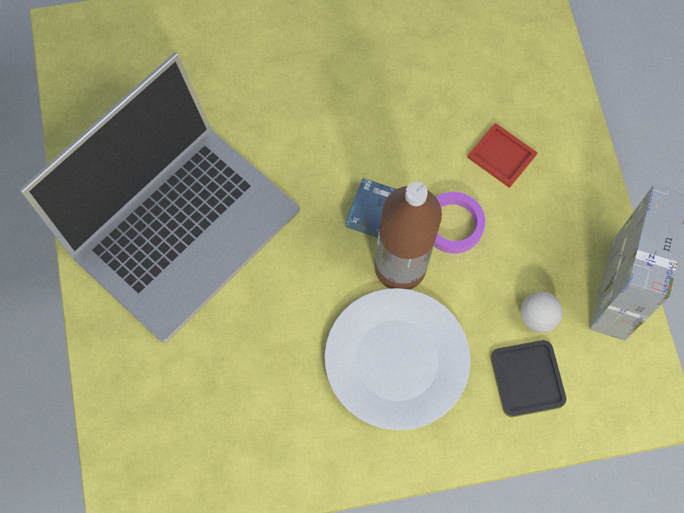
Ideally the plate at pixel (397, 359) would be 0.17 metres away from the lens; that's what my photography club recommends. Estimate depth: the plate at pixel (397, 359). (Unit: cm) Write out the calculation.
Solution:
Actual size ~ 23.1 cm
Edges: (346, 308), (448, 410)
Apparent size = sqrt((448 - 346)**2 + (410 - 308)**2) = 144 px
Focal length ~ 1070 px
Depth = focal length * actual size / apparent size = 1070 * 23.1 / 144 = 171.6 cm
